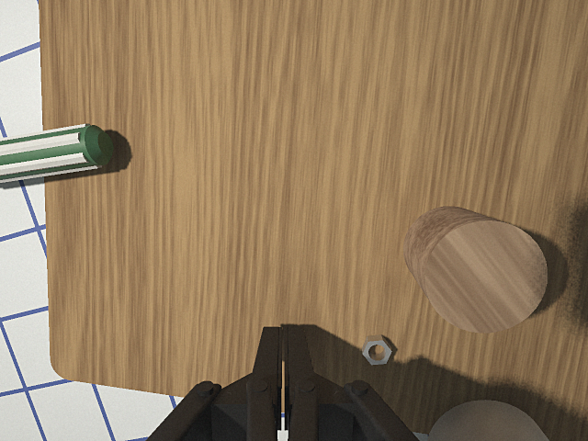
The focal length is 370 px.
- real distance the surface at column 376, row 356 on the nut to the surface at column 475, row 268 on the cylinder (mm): 62
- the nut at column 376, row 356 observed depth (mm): 145
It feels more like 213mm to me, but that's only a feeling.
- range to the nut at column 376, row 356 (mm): 145
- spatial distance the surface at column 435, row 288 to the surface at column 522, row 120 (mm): 71
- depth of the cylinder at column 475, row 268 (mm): 102
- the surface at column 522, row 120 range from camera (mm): 128
